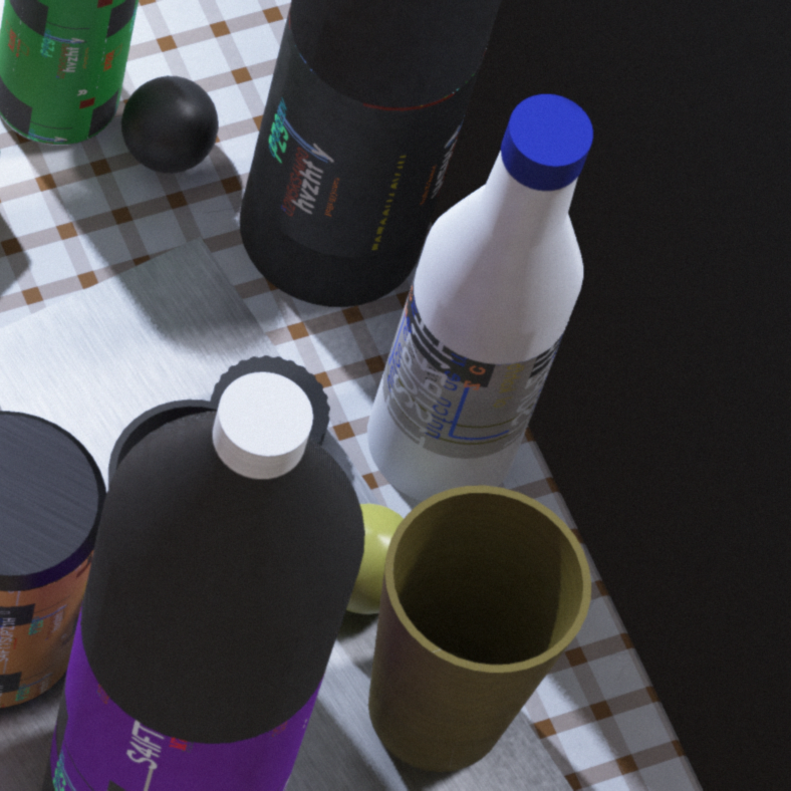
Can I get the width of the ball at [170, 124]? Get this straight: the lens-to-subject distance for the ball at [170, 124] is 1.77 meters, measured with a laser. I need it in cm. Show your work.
Depth ~ 177.0 cm (as stated)
Opposite edges: (121, 124), (218, 124)
Span in pixels = 218 - 121 = 97 px
Focal length ~ 4360 px
True span = depth * span in pixels / focal length = 177.0 * 97 / 4360 = 3.9 cm
